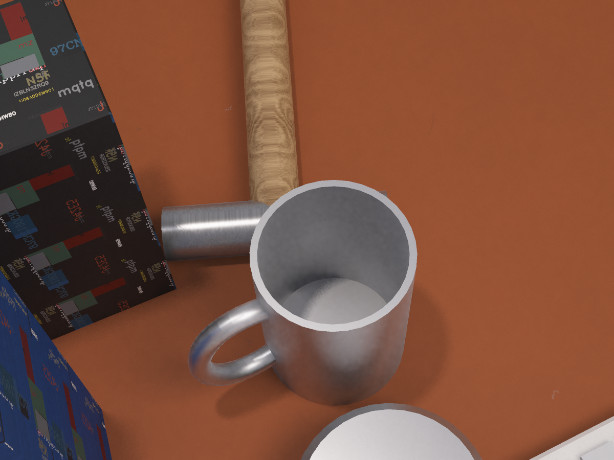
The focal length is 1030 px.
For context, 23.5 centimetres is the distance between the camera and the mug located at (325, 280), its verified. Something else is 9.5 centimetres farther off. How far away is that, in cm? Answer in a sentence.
That comes to 33 centimetres.
